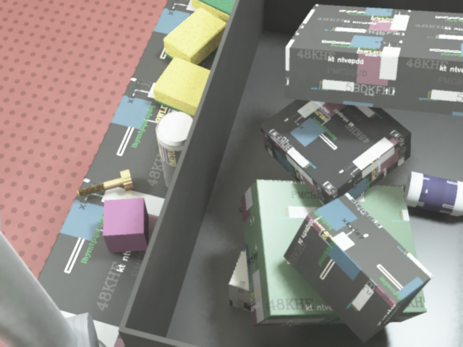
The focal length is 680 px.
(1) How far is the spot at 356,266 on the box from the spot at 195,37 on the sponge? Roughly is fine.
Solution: About 0.53 m
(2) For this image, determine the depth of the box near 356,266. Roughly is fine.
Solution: About 0.65 m
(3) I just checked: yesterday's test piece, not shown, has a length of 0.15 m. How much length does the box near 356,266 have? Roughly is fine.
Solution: About 0.14 m
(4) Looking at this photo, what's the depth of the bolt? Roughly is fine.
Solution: About 0.94 m
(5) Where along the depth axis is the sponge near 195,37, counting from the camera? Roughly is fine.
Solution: About 1.05 m
